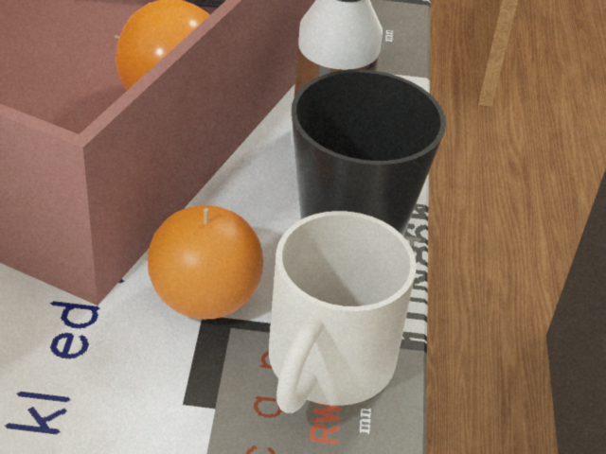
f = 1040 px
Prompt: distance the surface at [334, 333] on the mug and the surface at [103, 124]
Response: ~16.3 centimeters

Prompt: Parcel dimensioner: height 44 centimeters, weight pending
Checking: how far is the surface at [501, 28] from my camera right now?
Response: ~221.4 centimeters

